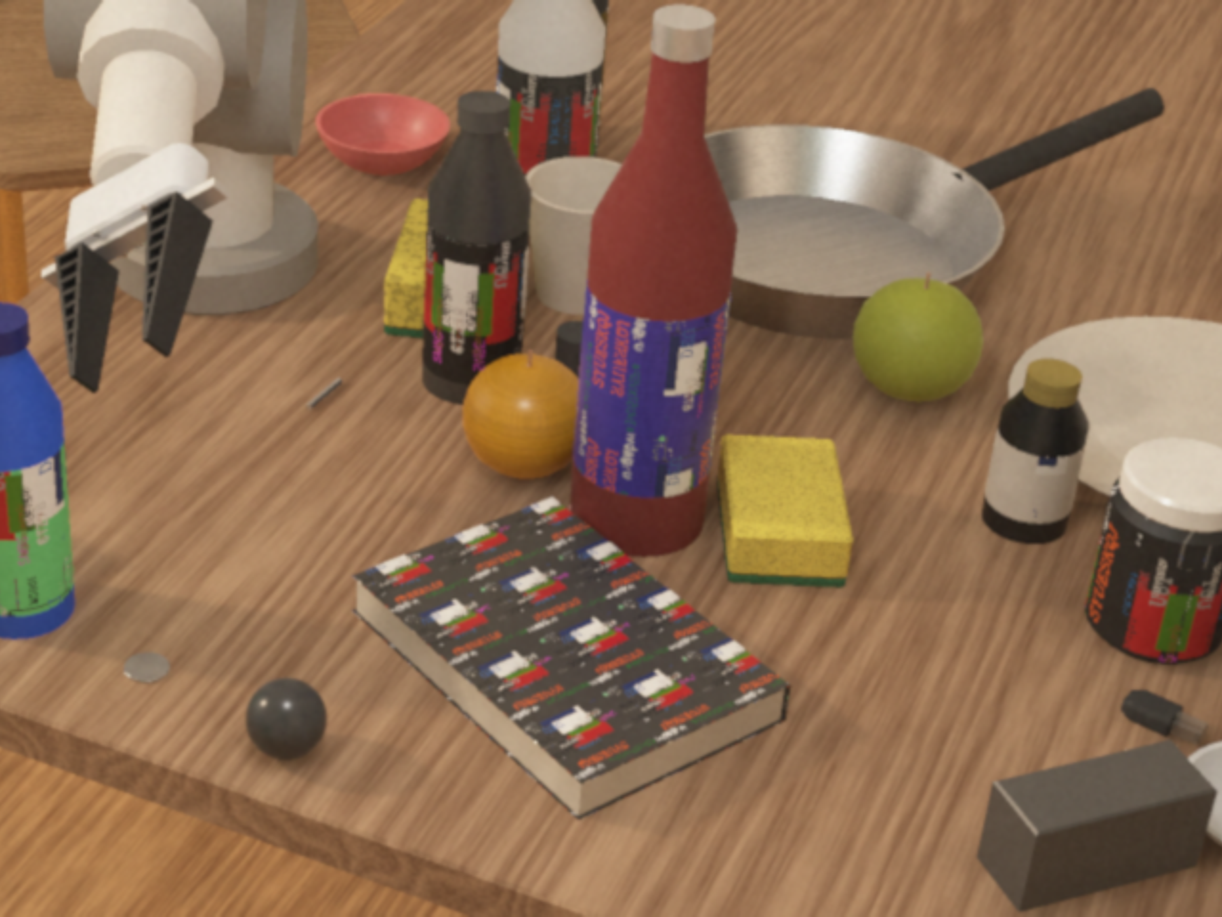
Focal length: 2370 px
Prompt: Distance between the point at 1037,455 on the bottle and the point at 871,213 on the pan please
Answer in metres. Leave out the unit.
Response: 0.39

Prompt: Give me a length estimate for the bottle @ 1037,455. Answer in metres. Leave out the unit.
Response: 0.1

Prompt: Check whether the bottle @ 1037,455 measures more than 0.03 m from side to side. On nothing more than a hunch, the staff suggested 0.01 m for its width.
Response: yes

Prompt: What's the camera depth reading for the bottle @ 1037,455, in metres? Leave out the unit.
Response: 1.29

